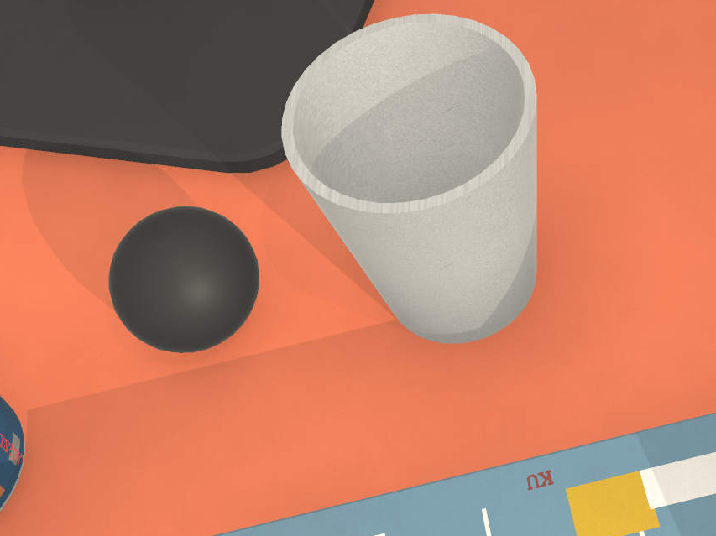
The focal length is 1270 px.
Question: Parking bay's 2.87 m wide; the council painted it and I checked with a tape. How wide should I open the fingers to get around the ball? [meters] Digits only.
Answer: 0.041

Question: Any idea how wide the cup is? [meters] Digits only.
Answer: 0.061

